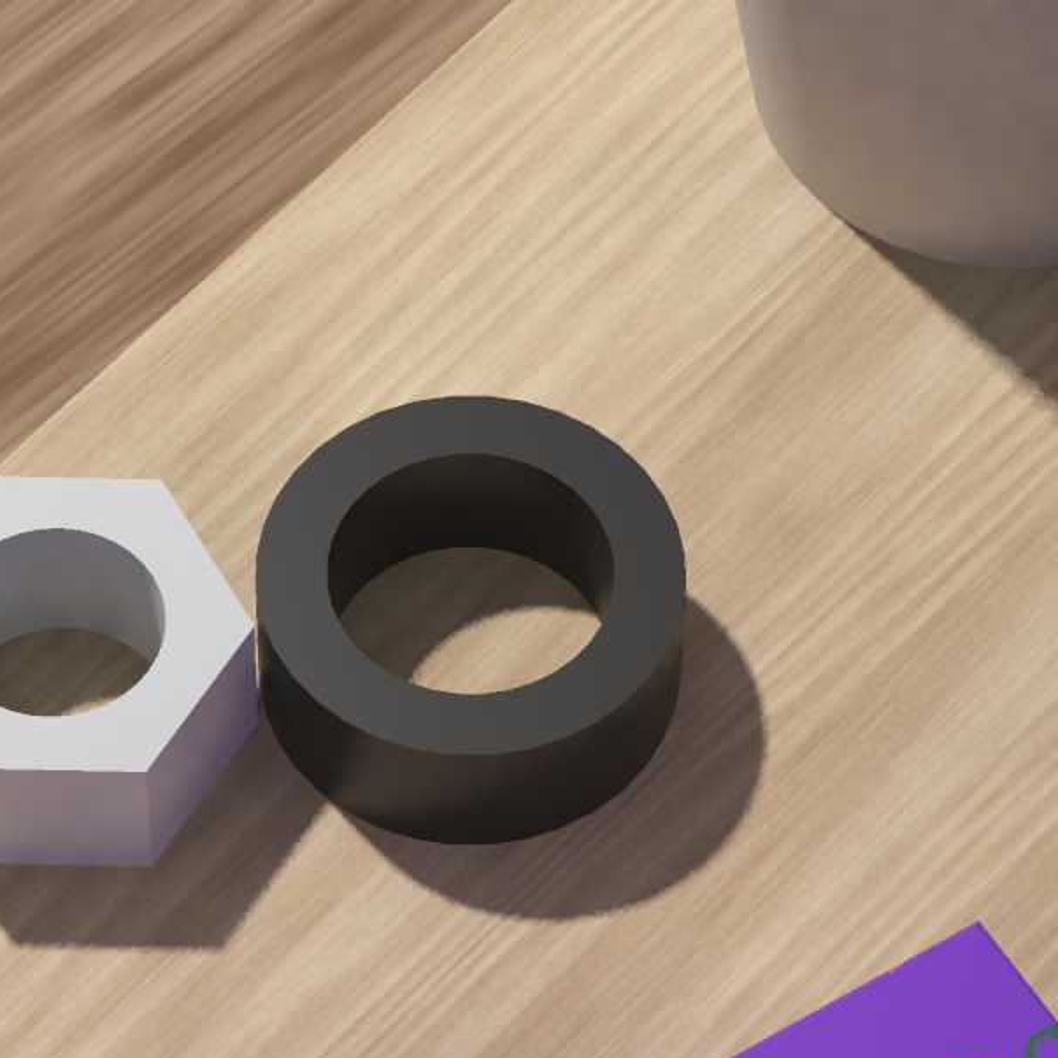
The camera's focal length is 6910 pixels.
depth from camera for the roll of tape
78.3 centimetres
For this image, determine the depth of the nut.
77.8 centimetres
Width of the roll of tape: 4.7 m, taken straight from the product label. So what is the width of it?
Roughly 4.7 centimetres. The 4.7 m figure must have the wrong number or unit.
